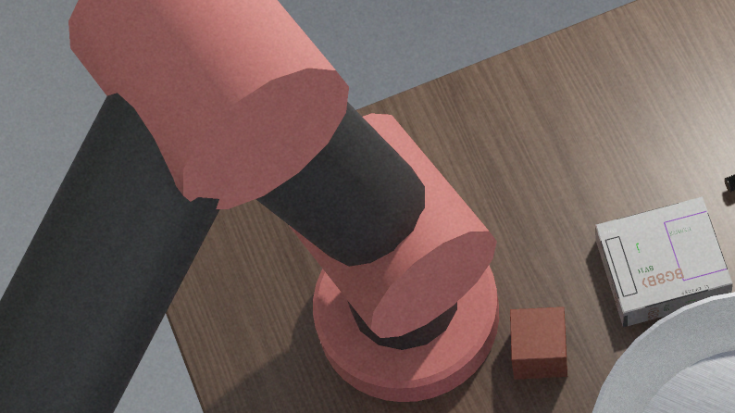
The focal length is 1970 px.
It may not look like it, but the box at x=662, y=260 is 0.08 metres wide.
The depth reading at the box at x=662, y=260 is 1.35 metres.
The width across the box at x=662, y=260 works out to 0.08 metres.
